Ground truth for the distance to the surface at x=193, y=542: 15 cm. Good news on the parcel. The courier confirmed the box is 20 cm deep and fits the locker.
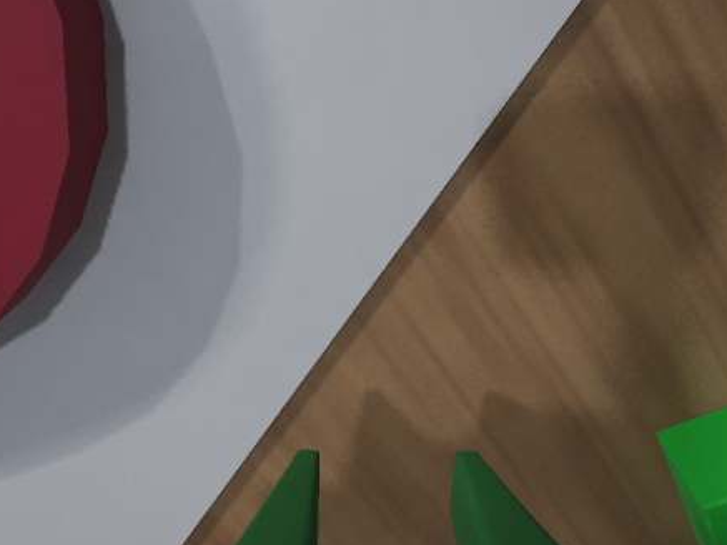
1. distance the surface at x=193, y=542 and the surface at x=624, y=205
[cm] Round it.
10
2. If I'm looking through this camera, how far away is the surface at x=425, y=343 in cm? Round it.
13
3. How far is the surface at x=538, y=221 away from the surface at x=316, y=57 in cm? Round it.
4
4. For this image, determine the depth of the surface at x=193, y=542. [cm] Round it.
15
